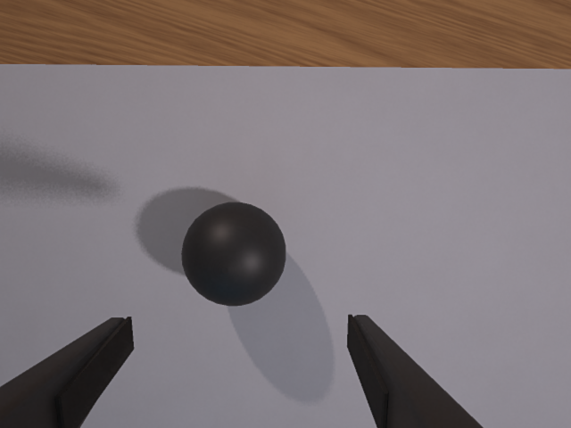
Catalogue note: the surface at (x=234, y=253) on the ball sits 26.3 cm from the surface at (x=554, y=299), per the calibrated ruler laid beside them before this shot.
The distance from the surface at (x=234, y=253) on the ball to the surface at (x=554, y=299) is 26.3 cm.
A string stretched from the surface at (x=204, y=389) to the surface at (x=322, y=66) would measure 28.2 cm.
